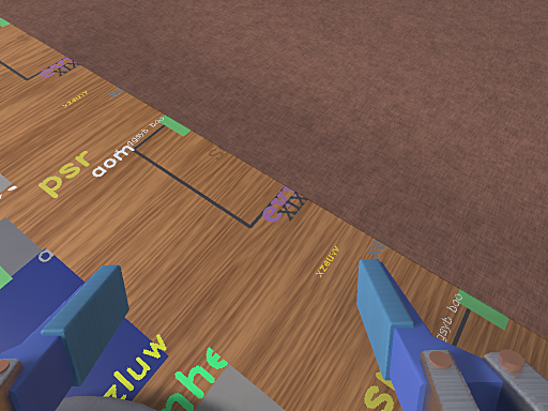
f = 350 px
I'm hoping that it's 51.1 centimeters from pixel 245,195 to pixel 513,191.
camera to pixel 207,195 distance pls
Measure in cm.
26.4 centimeters or so.
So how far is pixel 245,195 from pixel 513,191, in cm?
About 129.7 centimeters.
